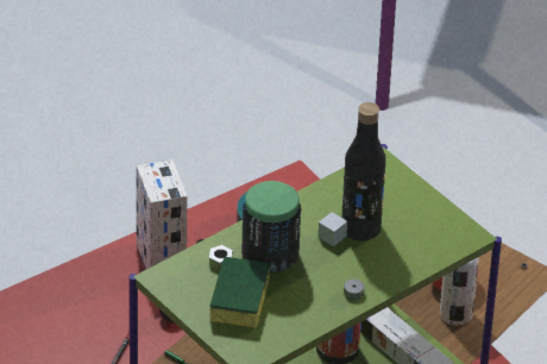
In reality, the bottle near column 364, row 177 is 0.06 m wide.
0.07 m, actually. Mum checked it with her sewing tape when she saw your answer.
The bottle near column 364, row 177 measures 0.07 m across.
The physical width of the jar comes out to 0.1 m.
